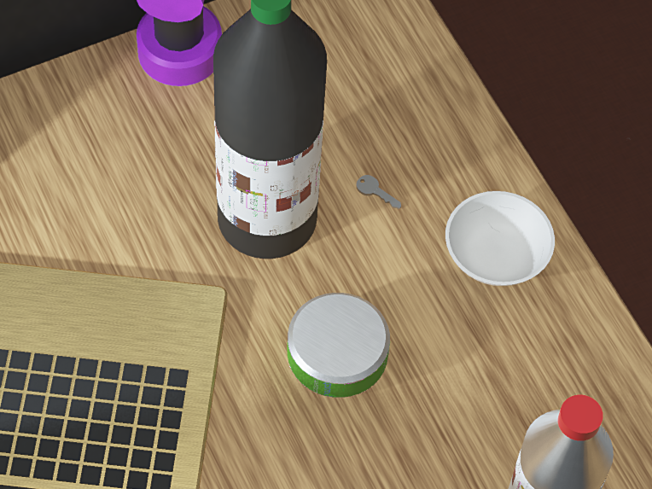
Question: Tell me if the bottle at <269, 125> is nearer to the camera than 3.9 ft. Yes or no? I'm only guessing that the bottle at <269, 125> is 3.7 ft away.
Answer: No

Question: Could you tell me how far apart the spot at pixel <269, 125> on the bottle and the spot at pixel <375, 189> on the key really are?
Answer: 0.8 ft

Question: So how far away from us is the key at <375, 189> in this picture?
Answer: 5.3 ft

